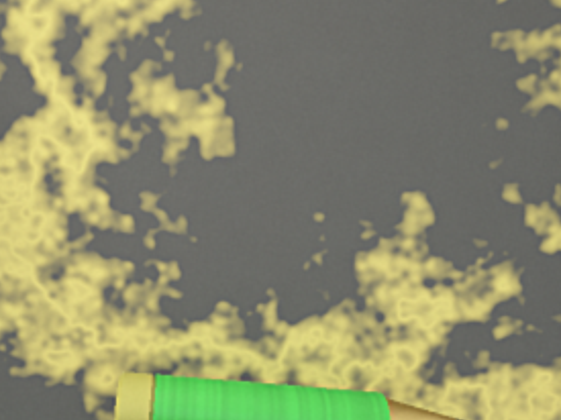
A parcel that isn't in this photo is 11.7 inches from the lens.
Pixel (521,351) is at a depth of 6.3 inches.
